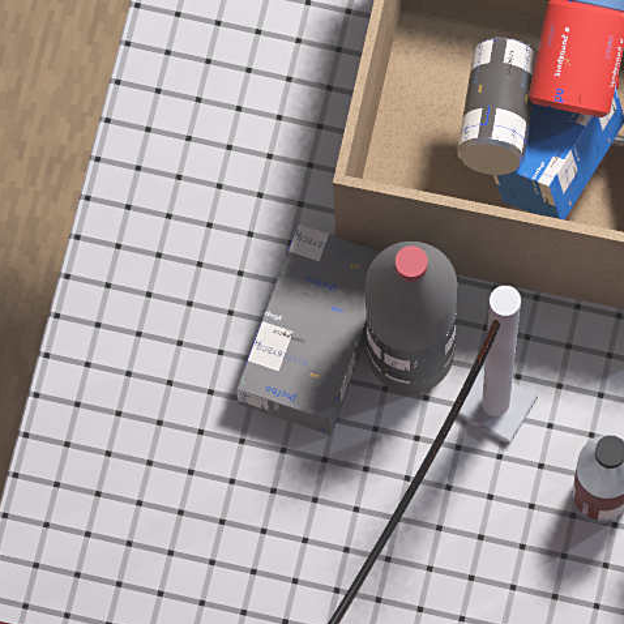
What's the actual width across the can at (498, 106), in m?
0.07 m
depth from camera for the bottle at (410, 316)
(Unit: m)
3.59 m
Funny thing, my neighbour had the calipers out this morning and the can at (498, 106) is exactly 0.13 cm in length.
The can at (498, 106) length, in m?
Roughly 0.13 m. The 0.13 cm figure must have the wrong number or unit.
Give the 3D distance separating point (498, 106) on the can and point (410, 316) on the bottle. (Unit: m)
0.25 m
